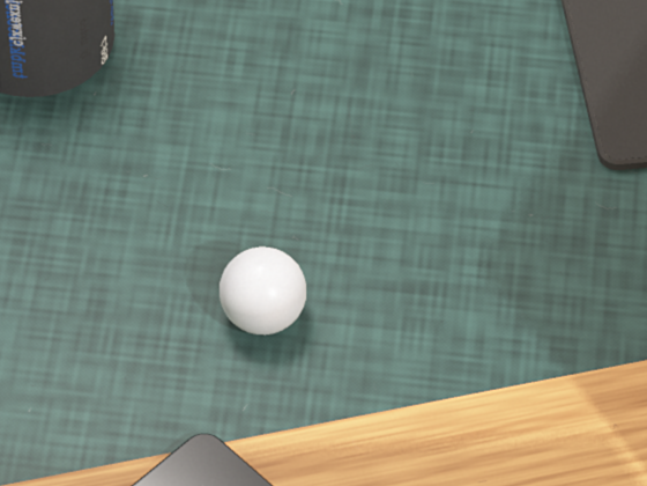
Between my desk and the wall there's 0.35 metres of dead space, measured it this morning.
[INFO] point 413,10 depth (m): 1.51
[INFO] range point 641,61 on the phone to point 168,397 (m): 0.32
